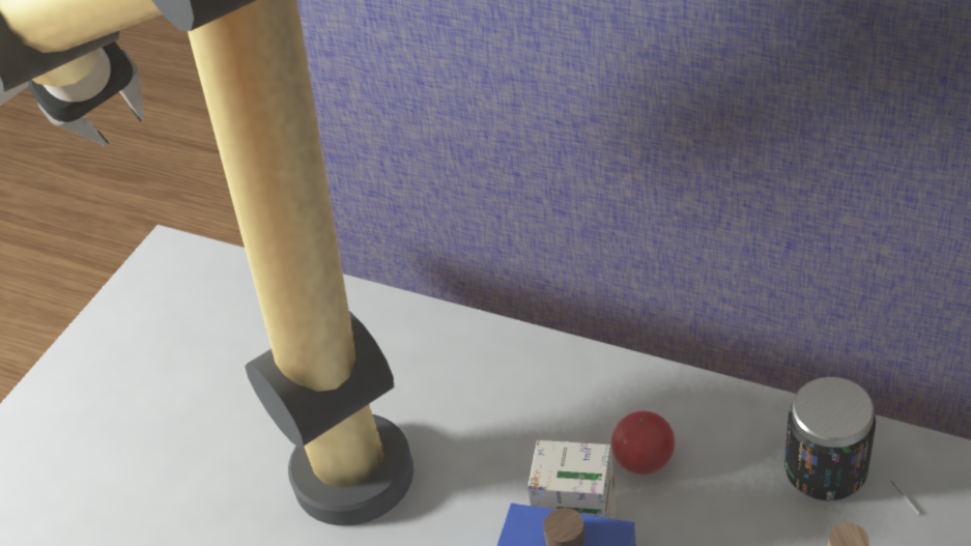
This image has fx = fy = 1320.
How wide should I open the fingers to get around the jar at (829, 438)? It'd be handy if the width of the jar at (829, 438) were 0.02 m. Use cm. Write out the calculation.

Distance ~ 131.3 cm
Opposite edges: (786, 435), (872, 442)
Size in pixels = sqrt((872 - 786)**2 + (442 - 435)**2) = 86 px
Real size = distance * size in pixels / focal length = 131.3 * 86 / 1320 = 8.6 cm
